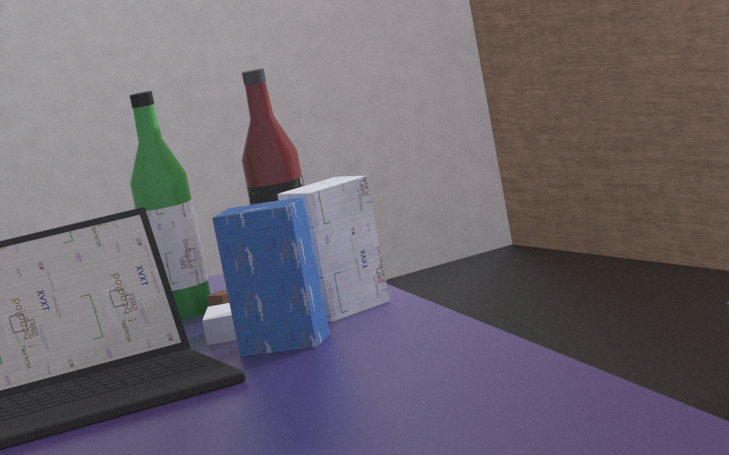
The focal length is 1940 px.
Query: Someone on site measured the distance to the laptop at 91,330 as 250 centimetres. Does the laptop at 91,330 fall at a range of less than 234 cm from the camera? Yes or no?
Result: no
